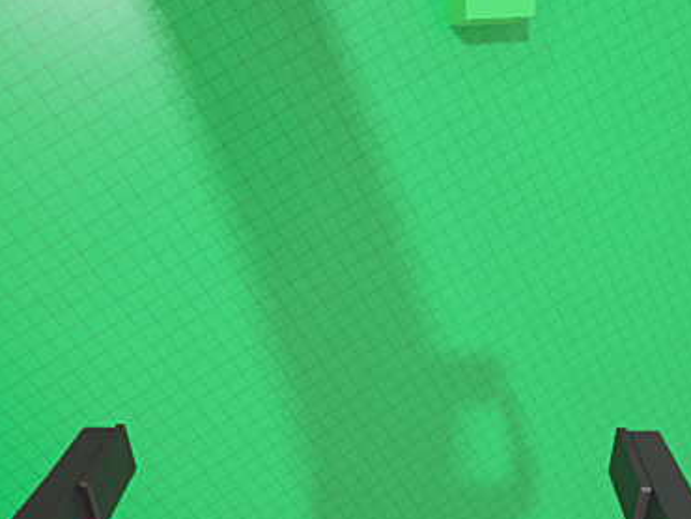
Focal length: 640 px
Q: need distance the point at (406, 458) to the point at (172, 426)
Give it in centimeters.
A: about 16.3 centimeters
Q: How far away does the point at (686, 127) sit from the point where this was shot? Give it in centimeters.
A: about 43.2 centimeters
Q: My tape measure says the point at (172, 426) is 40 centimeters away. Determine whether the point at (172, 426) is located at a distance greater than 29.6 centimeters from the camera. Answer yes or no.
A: yes
